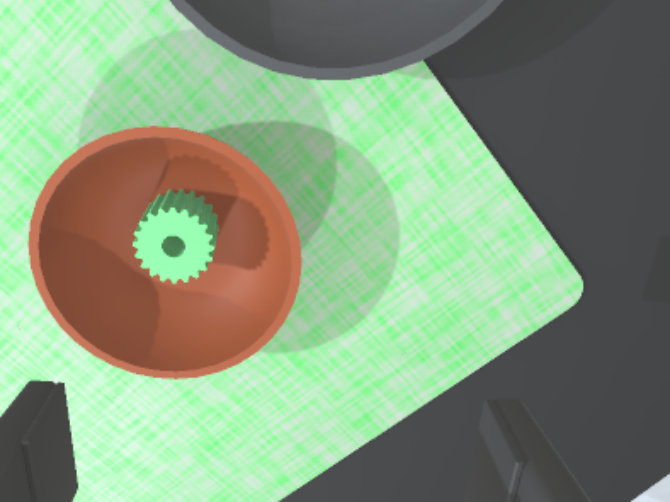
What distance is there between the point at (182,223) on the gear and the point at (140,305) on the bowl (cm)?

4.4 cm.

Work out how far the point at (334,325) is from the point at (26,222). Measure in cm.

11.4 cm.

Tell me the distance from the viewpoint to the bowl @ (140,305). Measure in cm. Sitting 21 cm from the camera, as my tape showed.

21 cm.

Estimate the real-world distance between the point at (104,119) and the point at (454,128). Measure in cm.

11.1 cm.

